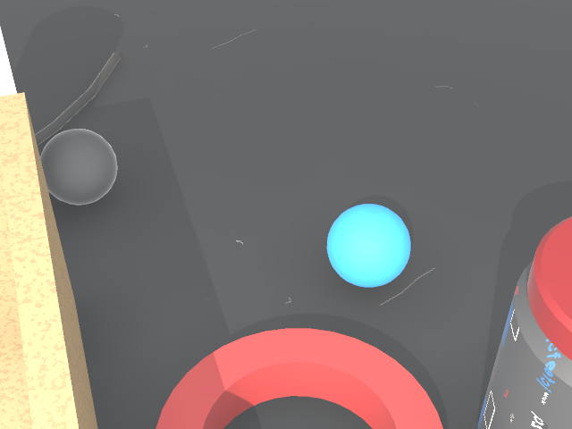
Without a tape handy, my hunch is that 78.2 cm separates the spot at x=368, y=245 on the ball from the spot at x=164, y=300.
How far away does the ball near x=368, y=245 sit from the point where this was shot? 39.2 cm
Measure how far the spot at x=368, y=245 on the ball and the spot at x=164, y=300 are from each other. 10.1 cm
